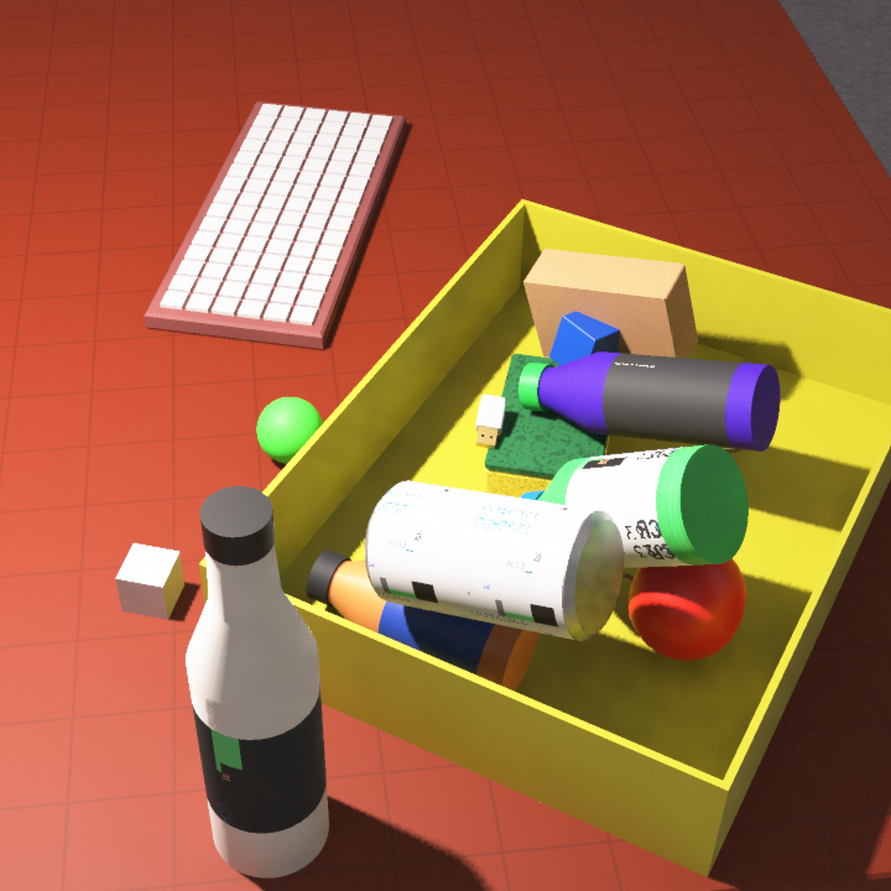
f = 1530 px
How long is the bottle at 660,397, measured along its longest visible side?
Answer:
159 millimeters
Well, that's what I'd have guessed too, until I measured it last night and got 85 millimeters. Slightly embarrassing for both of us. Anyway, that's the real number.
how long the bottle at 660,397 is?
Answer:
85 millimeters
